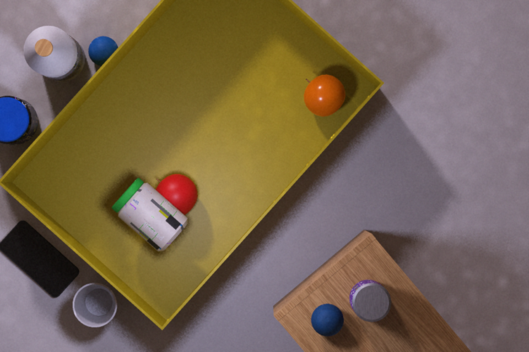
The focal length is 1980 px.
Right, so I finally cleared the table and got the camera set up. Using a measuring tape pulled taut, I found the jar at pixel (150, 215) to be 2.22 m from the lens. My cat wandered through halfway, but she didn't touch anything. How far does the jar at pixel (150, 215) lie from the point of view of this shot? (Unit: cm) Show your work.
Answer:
Depth = 222.0 cm, as given
No estimate is needed, so the answer is 222.0 cm.
